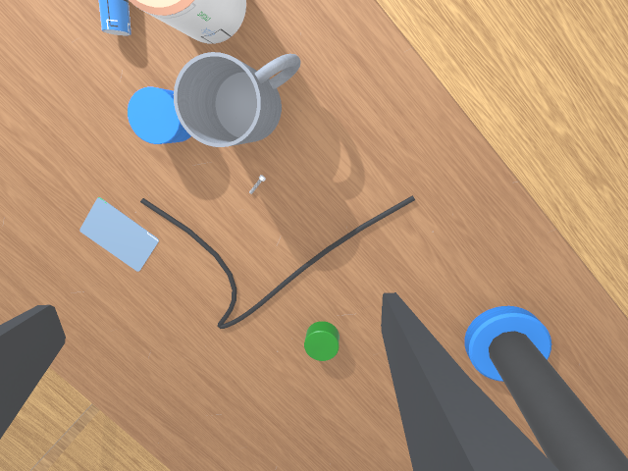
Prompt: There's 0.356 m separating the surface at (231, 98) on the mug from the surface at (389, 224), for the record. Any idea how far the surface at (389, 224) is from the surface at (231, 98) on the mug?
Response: 0.356 m

